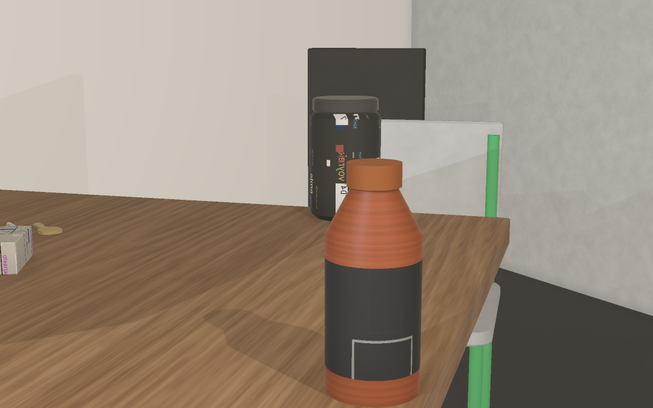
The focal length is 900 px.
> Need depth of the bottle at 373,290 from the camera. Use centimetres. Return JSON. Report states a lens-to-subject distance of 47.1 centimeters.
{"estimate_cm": 47.1}
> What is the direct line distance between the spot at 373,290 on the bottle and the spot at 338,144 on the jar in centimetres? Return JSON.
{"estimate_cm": 48.2}
